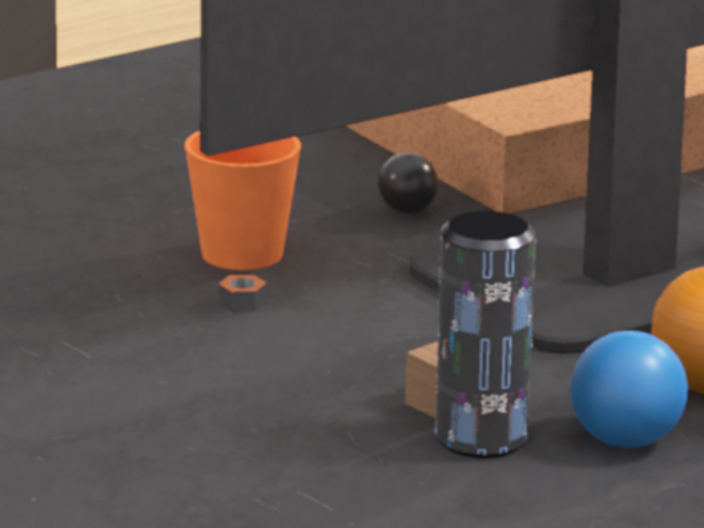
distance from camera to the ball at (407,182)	8 ft.
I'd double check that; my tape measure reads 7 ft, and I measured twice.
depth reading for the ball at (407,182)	7 ft.
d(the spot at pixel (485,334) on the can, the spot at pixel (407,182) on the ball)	1 ft.
